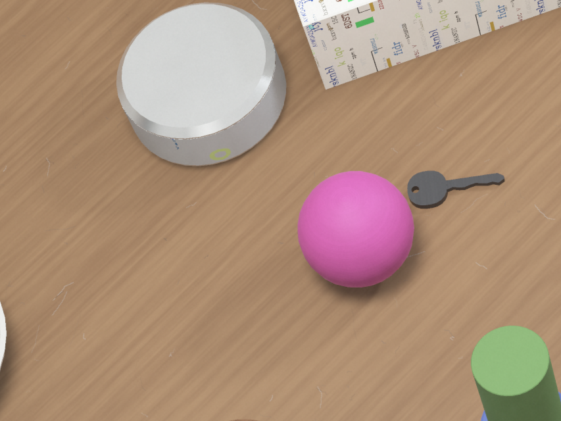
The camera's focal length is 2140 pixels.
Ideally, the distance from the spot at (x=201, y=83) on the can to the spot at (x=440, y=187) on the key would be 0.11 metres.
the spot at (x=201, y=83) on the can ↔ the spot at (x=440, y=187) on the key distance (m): 0.135
